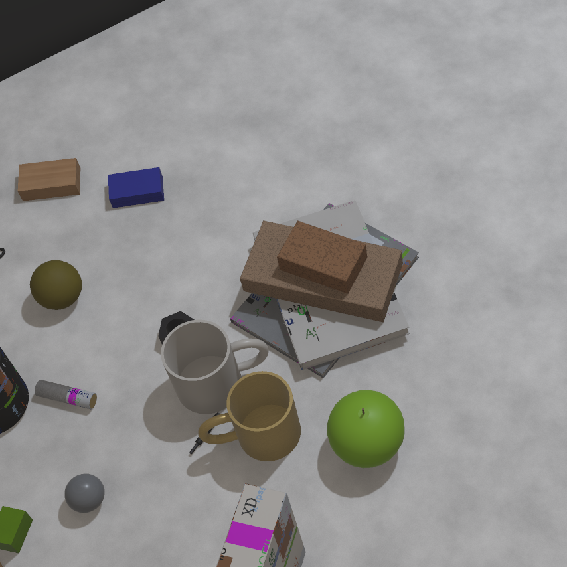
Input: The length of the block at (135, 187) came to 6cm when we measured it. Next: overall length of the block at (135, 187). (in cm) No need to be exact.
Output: 6cm
